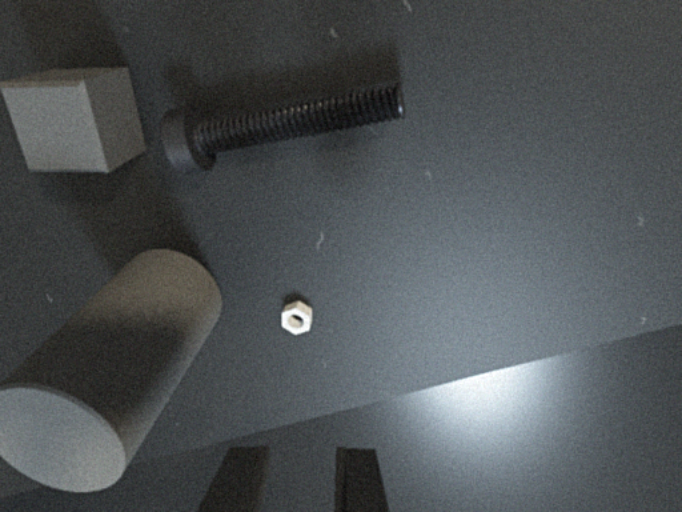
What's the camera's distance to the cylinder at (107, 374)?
12.9 centimeters

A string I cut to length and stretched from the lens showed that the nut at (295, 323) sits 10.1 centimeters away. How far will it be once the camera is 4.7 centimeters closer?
5.4 centimeters

